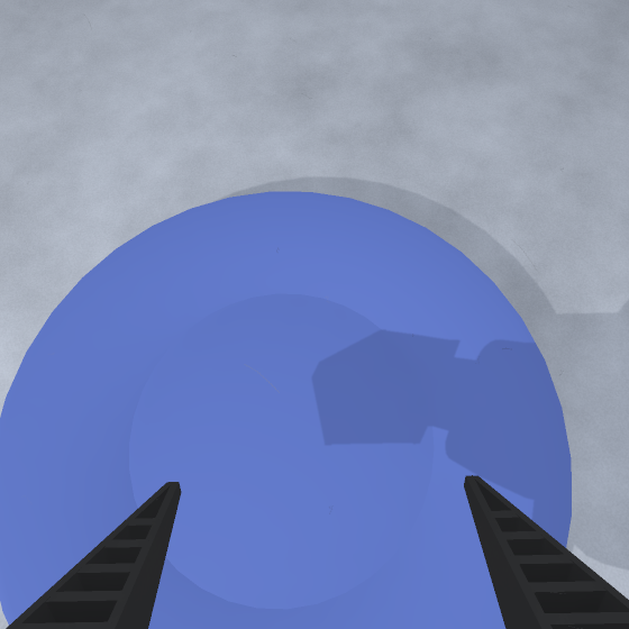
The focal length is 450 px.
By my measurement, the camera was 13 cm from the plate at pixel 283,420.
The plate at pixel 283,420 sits 13 cm from the camera.
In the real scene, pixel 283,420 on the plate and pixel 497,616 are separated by 7 cm, point to point.
